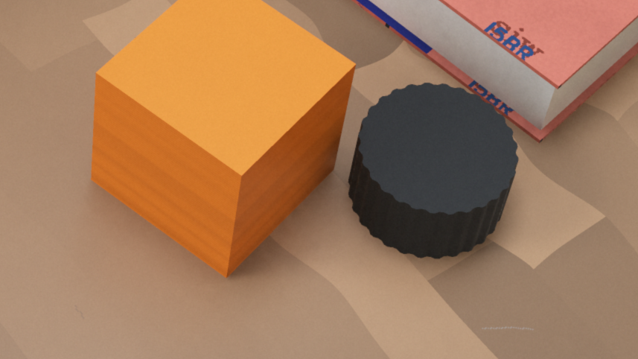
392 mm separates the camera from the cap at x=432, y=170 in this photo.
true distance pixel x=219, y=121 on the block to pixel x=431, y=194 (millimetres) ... 45
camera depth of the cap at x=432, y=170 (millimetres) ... 392
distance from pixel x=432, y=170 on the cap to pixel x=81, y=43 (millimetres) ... 79
